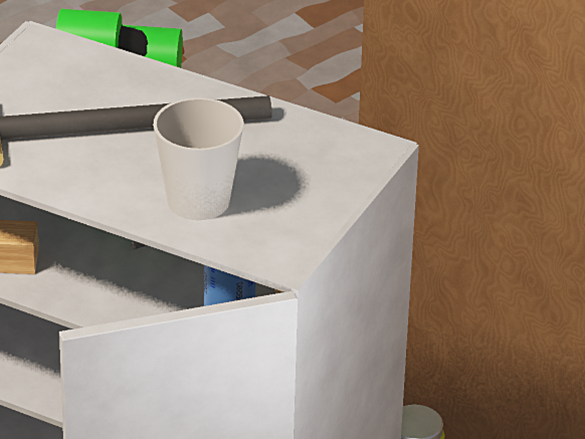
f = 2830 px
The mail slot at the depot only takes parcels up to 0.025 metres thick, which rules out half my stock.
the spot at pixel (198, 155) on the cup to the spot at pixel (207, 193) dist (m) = 0.06
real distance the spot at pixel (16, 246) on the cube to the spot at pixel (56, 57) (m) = 0.23
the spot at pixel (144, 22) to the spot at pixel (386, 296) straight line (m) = 2.45
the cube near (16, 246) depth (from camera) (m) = 3.01
